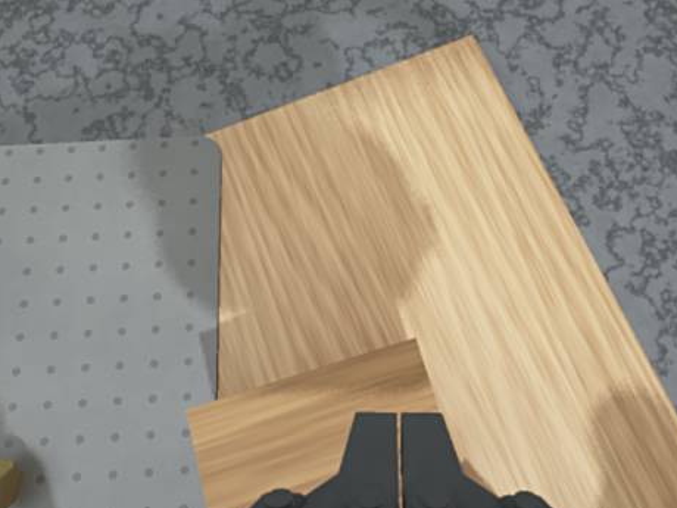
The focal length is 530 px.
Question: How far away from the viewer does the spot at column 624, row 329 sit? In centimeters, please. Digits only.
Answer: 18.9

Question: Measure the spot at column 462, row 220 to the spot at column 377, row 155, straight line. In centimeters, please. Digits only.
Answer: 4.4

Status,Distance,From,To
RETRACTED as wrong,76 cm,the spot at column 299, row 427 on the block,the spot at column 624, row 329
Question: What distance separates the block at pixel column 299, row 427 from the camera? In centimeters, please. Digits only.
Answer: 15.6

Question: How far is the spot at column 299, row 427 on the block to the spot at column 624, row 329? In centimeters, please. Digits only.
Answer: 12.6

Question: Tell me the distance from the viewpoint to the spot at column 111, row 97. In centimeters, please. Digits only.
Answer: 127.5

